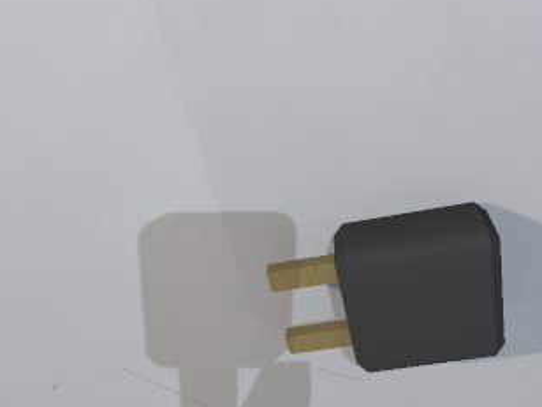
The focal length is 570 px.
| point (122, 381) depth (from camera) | 18.6cm |
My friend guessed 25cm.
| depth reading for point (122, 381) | 18.6cm |
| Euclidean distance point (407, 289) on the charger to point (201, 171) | 6cm |
